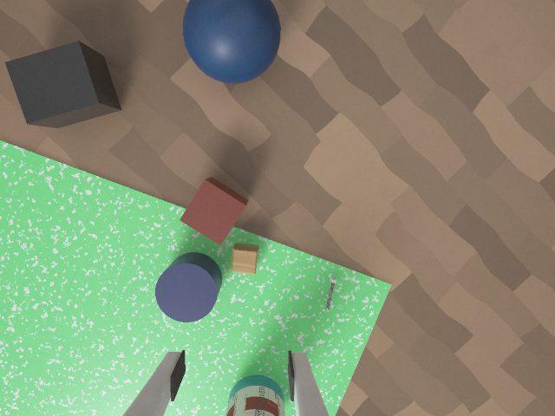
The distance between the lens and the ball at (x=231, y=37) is 22.8 centimeters.
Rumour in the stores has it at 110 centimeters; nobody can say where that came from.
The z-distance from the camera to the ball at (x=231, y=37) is 22.8 centimeters.
